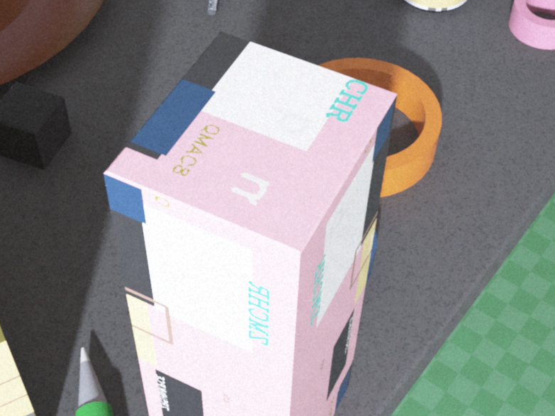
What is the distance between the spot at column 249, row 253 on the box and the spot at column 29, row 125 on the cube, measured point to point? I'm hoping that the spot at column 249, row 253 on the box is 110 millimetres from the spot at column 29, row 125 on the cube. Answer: 294 millimetres.
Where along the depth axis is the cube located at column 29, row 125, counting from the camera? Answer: 538 millimetres.
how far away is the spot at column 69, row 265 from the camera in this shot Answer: 518 millimetres.
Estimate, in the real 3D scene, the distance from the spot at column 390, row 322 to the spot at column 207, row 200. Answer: 240 millimetres.
